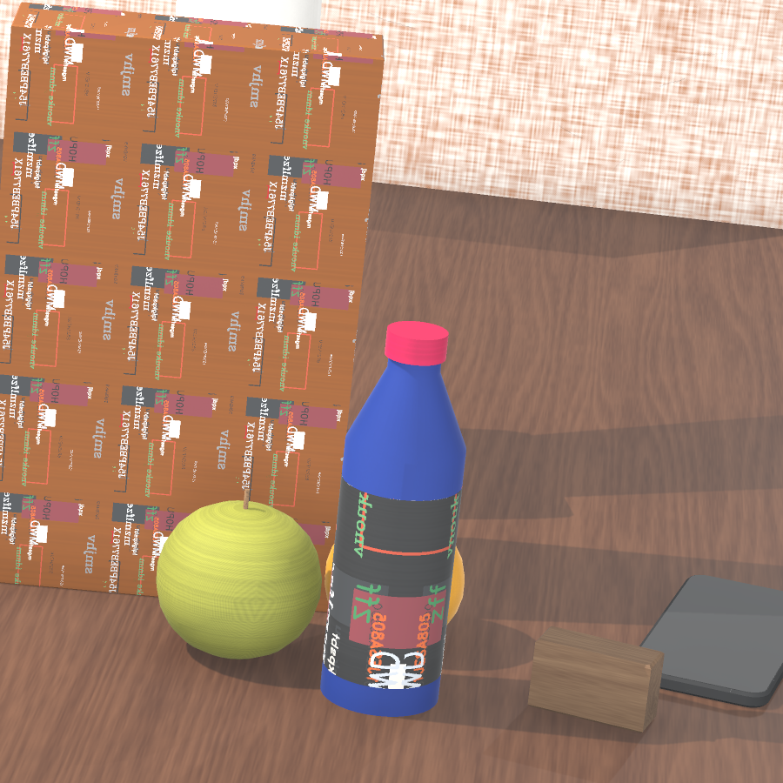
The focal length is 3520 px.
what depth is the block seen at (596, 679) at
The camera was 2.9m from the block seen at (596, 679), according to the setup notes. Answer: 2.9m.
